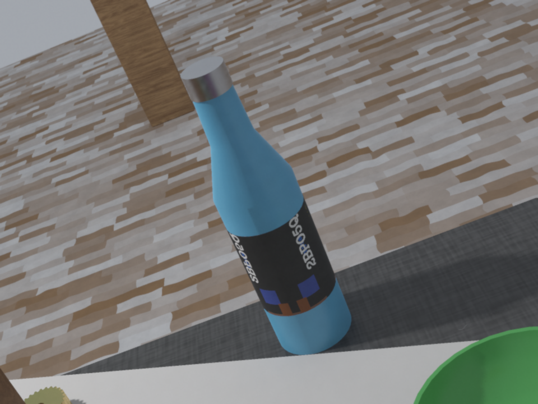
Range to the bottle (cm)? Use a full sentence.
The camera sees the bottle at a depth of 55.6 centimetres.
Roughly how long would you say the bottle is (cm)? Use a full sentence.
Along its longest axis, the bottle measures 23.5 centimetres.
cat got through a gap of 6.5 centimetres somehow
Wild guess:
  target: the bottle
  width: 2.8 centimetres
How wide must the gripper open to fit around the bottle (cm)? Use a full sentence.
Edge to edge, the bottle spans 5.8 centimetres.
